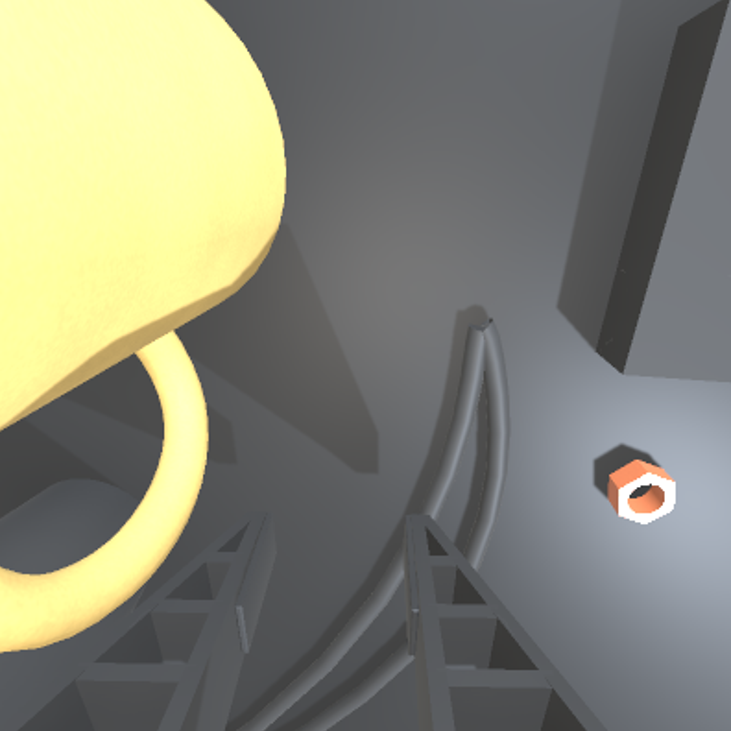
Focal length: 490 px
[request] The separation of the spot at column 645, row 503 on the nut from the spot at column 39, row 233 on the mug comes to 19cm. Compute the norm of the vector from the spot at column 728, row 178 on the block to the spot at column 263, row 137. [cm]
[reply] 11.3
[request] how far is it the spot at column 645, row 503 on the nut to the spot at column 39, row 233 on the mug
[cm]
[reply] 19
